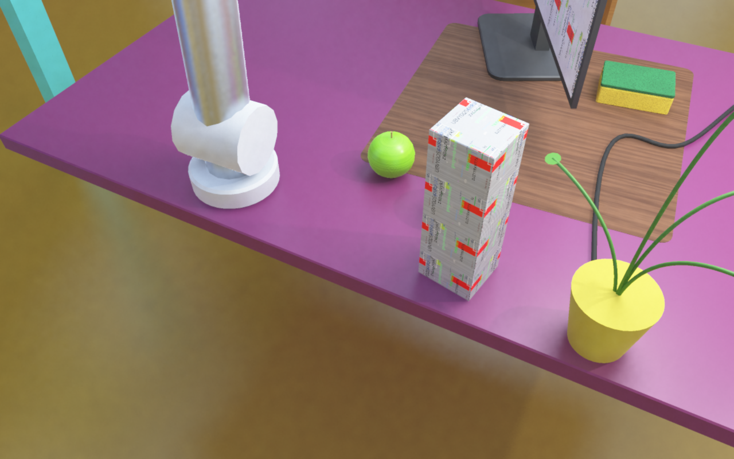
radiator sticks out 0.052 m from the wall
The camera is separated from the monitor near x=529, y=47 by 1.12 m.
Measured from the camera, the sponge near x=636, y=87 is 0.99 m away.
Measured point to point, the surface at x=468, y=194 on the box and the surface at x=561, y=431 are 0.87 m apart.
